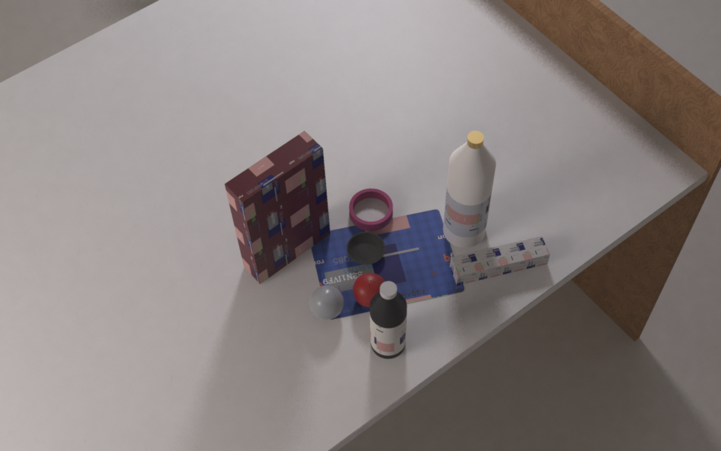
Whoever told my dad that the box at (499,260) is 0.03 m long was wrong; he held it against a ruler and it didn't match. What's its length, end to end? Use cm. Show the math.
Distance ≈ 197.6 cm
Edges: (451, 271), (547, 249)
Apparent span = sqrt((547 - 451)^2 + (271 - 249)^2) = 98 px
Focal length ≈ 990 px
True span = distance * apparent span / focal length = 197.6 * 98 / 990 = 19.6 cm
